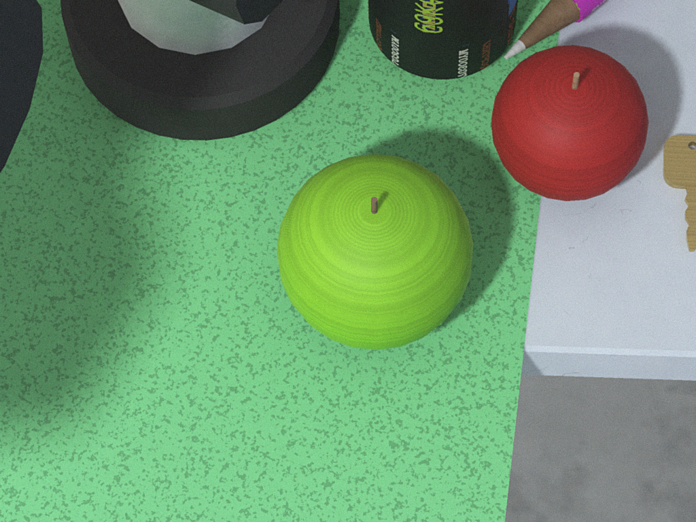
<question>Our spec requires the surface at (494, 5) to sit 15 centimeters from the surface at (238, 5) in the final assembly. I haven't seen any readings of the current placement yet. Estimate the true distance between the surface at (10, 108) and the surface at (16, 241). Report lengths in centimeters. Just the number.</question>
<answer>25</answer>
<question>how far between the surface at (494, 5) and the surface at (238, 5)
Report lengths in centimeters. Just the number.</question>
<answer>13</answer>
